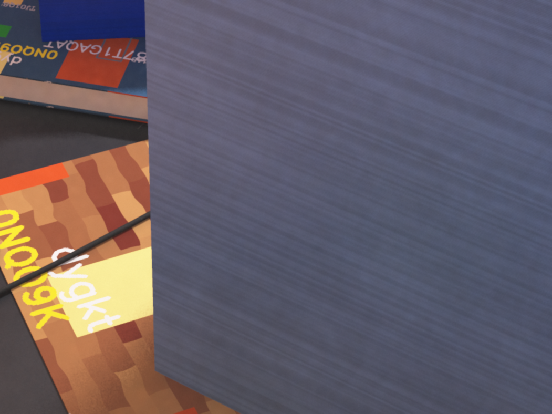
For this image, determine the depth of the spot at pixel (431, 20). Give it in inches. Roughly 22 in from the viewpoint.
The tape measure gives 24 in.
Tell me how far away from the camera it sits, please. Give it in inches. That's given as 24 in.
